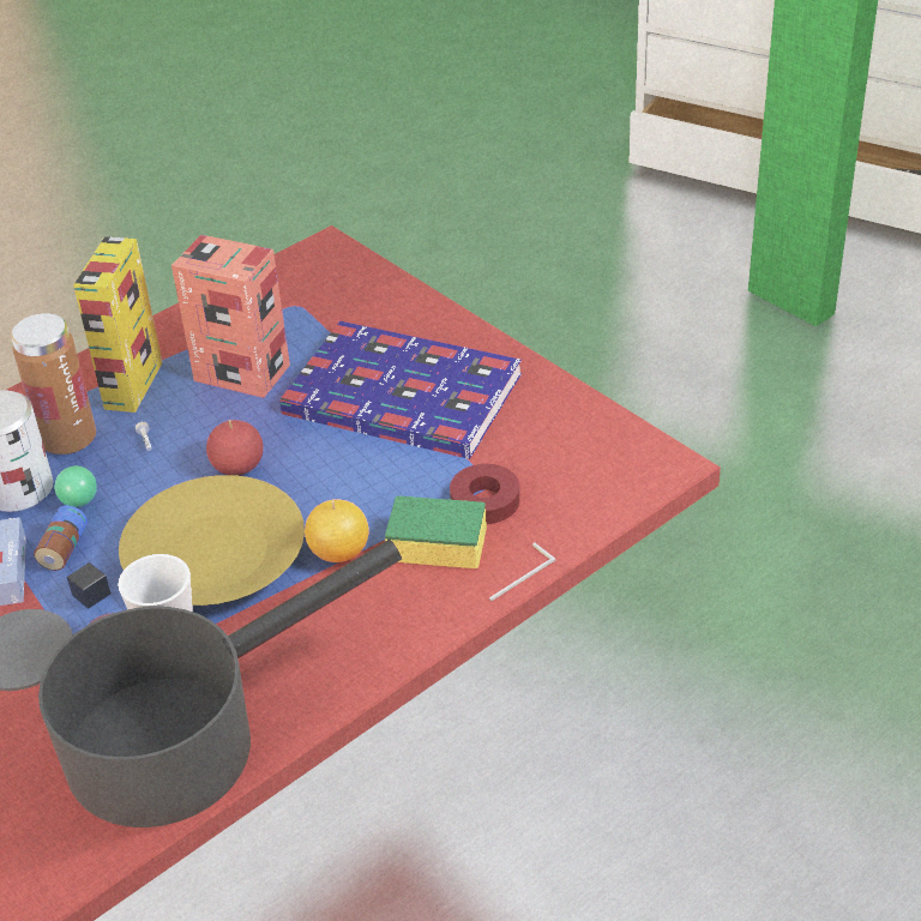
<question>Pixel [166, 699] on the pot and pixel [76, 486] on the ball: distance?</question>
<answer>Roughly 1 foot.</answer>
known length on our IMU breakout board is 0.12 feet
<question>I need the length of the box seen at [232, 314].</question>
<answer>Roughly 0.6 feet.</answer>
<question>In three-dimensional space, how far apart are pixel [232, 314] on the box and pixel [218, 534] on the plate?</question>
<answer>Roughly 0.8 feet.</answer>
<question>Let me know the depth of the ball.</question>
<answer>Roughly 5.3 feet.</answer>
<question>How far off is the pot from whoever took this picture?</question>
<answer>Roughly 4.7 feet.</answer>
